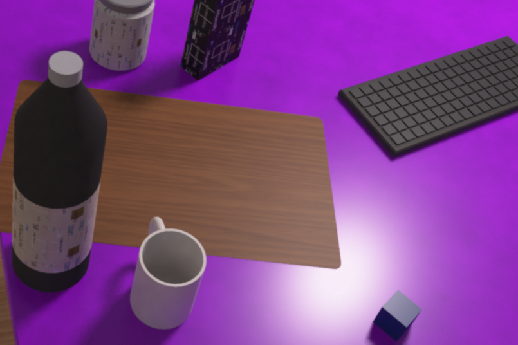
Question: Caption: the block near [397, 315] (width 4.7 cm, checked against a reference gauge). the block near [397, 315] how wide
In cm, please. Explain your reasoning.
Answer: Real size: about 4.7 cm (your figure)
Answer: 4.7 cm
